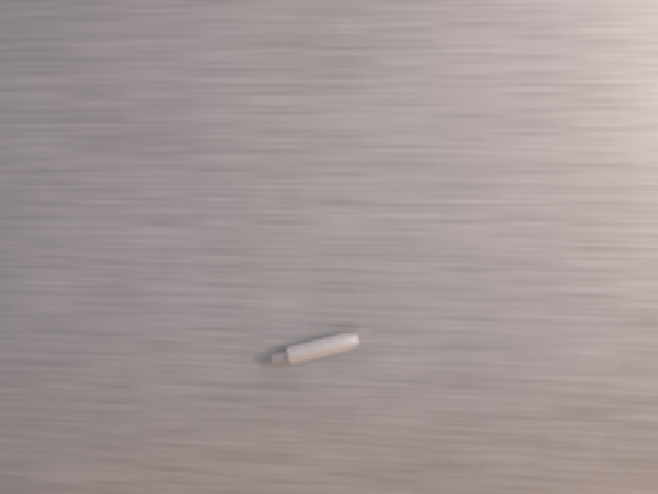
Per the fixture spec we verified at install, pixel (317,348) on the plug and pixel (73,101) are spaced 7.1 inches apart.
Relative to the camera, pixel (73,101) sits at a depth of 14 inches.
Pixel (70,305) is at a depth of 14.8 inches.
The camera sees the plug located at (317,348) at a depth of 14.2 inches.
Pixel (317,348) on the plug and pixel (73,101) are 7.1 inches apart.
